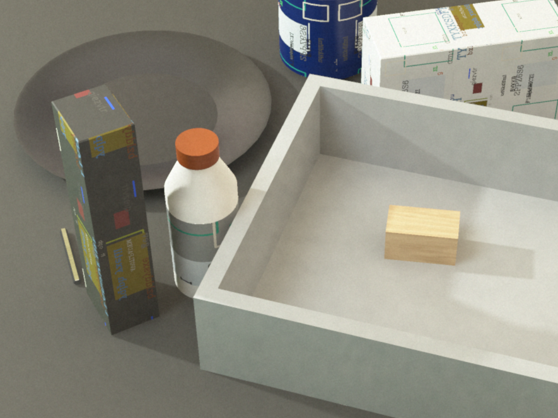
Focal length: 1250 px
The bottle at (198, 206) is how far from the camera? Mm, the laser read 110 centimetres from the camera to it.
110 centimetres
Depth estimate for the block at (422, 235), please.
Around 118.2 centimetres
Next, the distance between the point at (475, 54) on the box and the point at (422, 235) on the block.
Around 21.9 centimetres
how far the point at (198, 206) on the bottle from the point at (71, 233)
Around 20.6 centimetres
